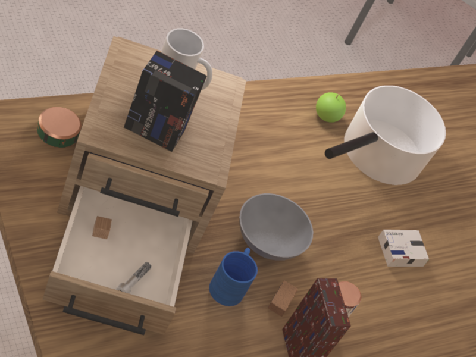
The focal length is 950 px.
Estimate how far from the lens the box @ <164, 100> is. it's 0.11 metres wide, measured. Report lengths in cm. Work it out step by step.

Real size ≈ 11.0 cm, as given
Endpoints: (137, 87), (191, 114)
Size in pixels = √((191 − 137)² + (114 − 87)²) = 60 px
Distance = focal length × real size ÷ size in pixels = 950 × 11.0 ÷ 60 = 174.2 cm
